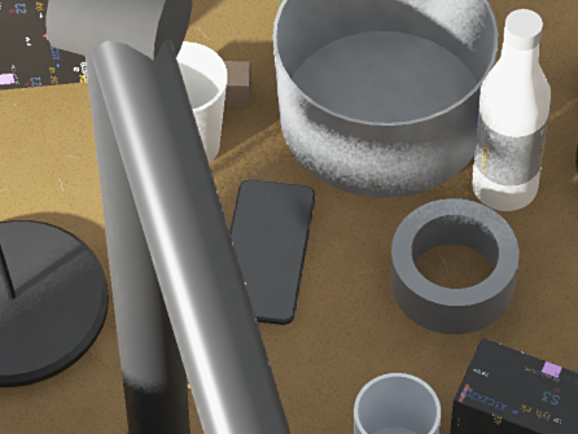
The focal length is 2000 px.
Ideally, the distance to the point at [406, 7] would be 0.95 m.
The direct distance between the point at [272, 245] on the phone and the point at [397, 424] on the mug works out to 0.21 m.
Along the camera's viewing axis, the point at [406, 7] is 1.88 m out.
